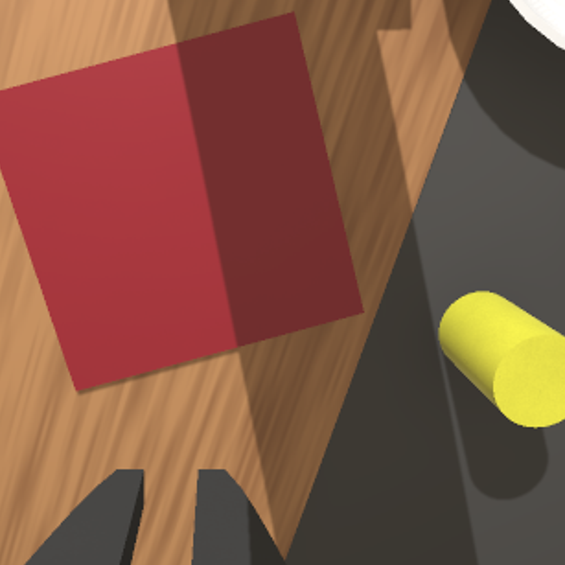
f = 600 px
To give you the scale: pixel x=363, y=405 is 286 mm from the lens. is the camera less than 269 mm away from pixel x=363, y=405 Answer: no
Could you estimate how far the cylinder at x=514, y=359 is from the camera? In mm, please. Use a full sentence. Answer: The camera is separated from the cylinder at x=514, y=359 by 232 mm.
